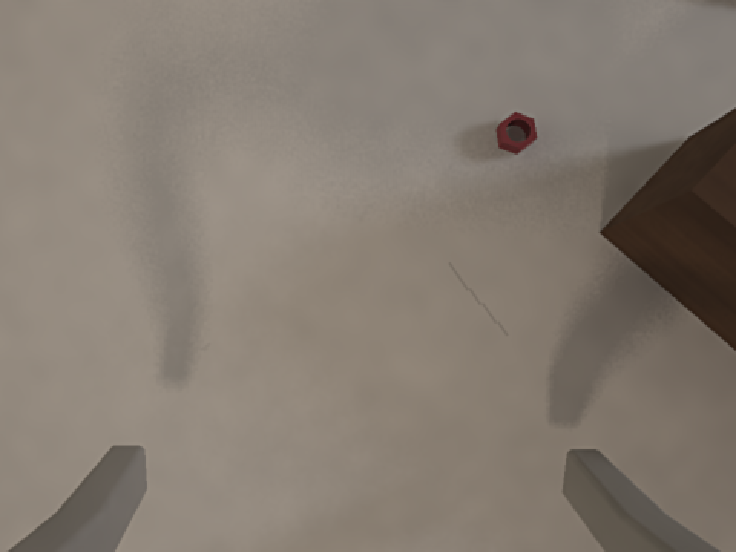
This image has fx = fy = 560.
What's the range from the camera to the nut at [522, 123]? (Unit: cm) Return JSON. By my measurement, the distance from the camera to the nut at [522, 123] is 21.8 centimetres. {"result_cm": 21.8}
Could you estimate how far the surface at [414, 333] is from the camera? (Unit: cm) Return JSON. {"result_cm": 21.3}
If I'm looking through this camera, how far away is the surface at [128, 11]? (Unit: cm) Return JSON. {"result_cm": 22.7}
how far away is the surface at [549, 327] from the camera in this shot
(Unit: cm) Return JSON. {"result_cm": 21.3}
